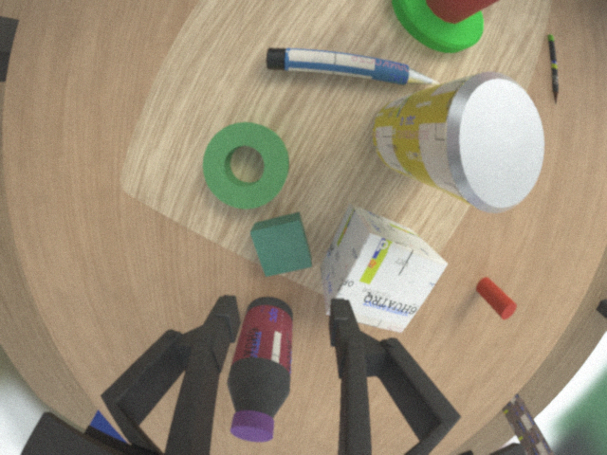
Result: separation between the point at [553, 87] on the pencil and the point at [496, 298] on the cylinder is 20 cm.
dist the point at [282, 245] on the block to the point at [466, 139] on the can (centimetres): 12
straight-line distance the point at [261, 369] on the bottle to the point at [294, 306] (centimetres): 7
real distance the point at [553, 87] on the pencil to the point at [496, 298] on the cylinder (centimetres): 20
